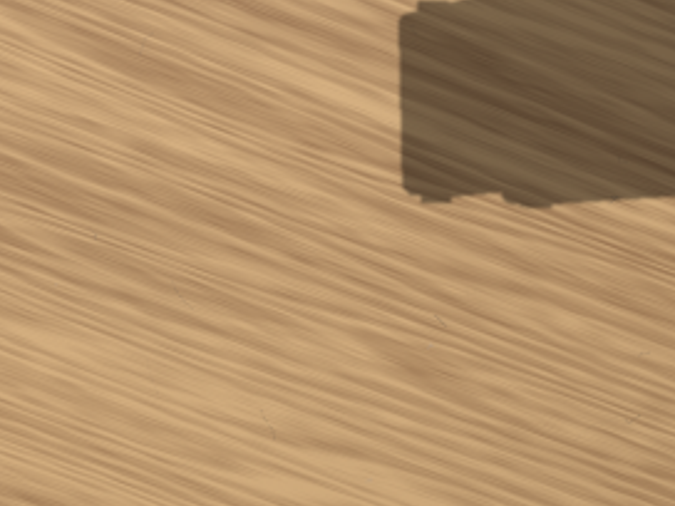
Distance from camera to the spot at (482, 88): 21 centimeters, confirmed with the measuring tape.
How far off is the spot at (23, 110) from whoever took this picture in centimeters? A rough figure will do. ~22 centimeters
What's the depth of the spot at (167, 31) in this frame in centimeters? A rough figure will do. ~21 centimeters
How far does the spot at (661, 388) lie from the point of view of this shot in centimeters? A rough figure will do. ~23 centimeters
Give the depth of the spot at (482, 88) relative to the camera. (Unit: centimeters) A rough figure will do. 21 centimeters
